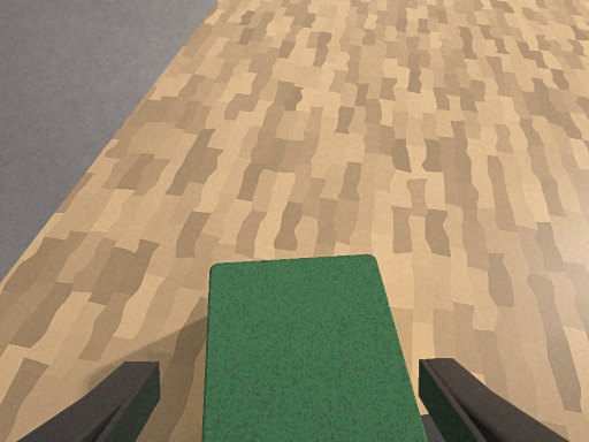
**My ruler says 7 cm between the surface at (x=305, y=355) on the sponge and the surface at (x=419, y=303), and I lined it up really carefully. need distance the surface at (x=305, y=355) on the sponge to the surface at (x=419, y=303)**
7 cm

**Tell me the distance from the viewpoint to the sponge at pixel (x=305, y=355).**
12.5 cm

